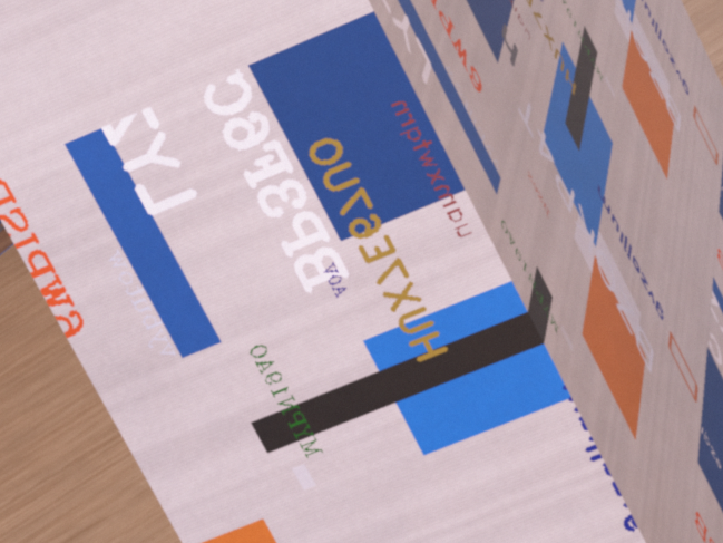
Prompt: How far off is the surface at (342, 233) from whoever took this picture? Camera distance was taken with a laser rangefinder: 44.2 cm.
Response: 44.2 cm.

